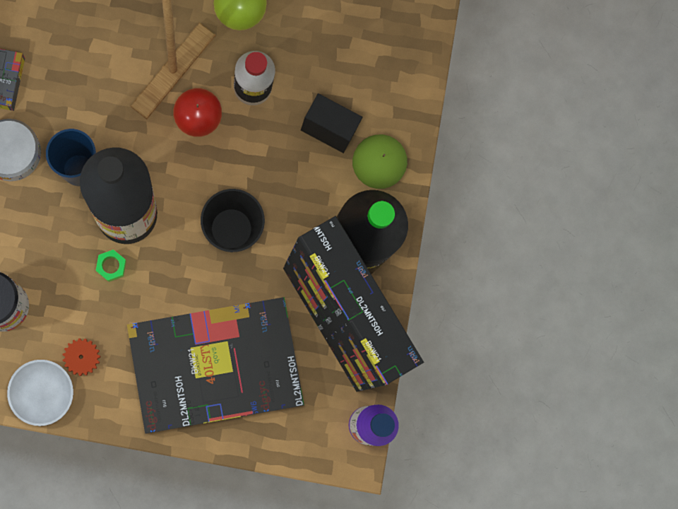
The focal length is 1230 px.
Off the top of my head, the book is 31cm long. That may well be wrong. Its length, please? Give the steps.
Distance ≈ 171.4 cm
Edges: (136, 379), (293, 350)
Apparent size = √((293 - 136)² + (379 - 350)²) = 160 px
Real size = distance · apparent size / focal length = 171.4 · 160 / 1230 = 22.3 cm
